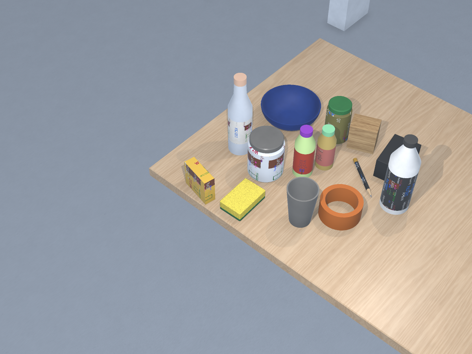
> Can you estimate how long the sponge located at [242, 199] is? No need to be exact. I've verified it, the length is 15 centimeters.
15 centimeters
